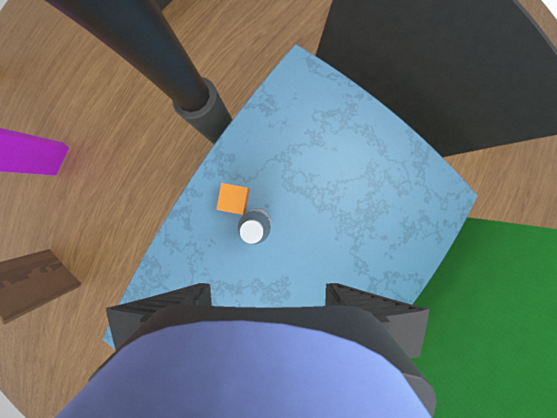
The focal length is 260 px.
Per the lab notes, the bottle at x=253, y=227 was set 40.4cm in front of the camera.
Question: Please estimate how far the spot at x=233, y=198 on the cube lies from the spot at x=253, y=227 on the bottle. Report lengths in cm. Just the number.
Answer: 13.8

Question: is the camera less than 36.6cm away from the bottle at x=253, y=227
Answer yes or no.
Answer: no

